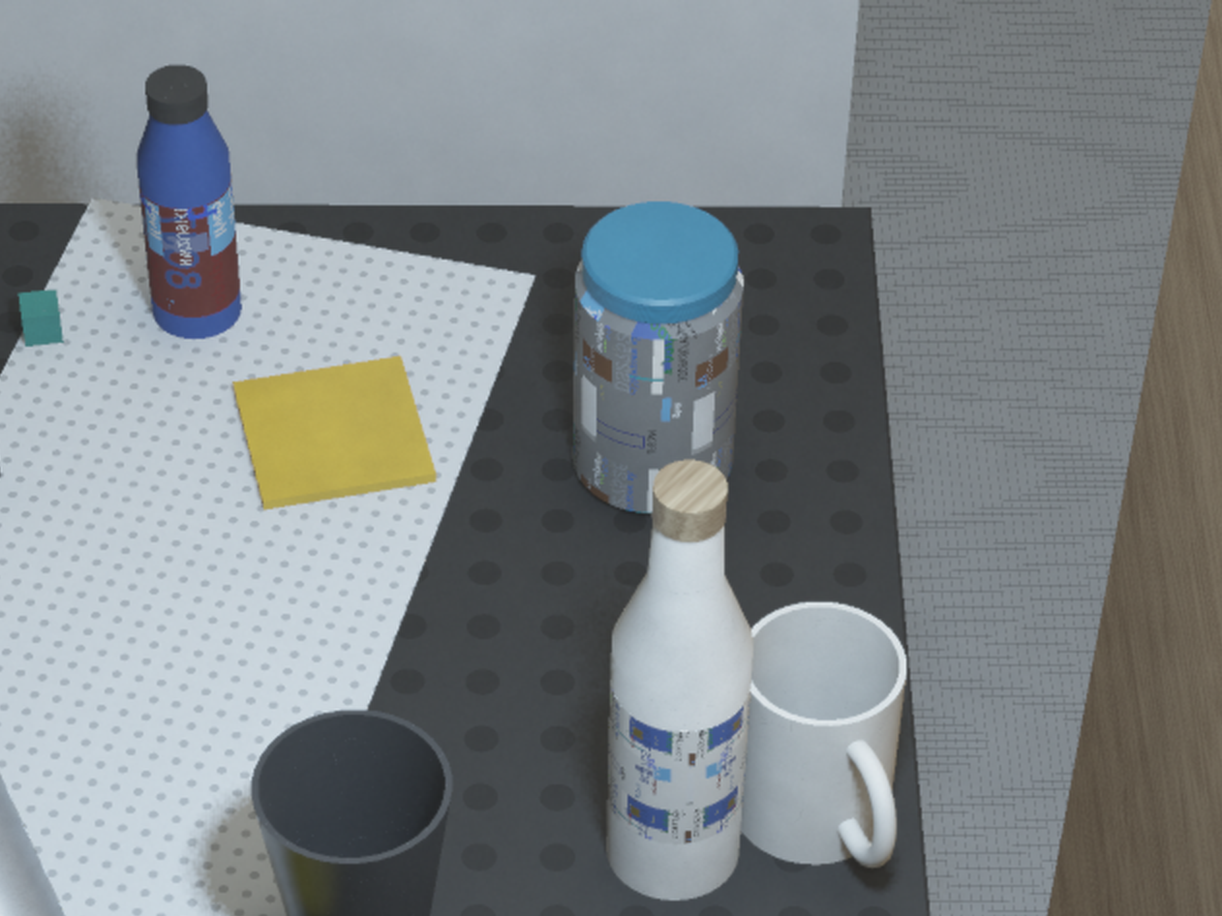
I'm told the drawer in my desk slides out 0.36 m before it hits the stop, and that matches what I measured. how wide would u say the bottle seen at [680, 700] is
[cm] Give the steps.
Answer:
Distance from the camera ≈ 150.1 cm
Endpoints: (610, 676), (749, 684)
Size in the image = √((749 − 610)² + (684 − 676)²) = 139 px
Focal length ≈ 3570 px
True size = distance from the camera × size in the image / focal length = 150.1 × 139 / 3570 = 5.8 cm
